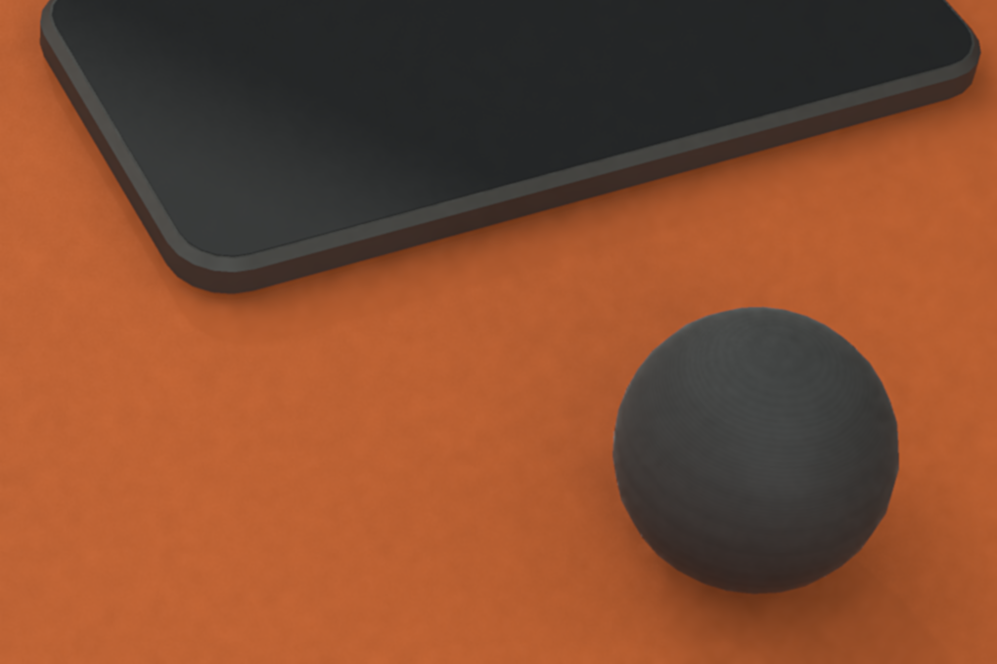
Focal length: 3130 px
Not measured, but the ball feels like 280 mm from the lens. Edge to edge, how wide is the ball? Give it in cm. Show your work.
Distance from the camera ≈ 46.1 cm
Endpoints: (612, 450), (898, 450)
Size in the image = 898 - 612 = 286 px
True size = distance from the camera × size in the image / focal length = 46.1 × 286 / 3130 = 4.2 cm
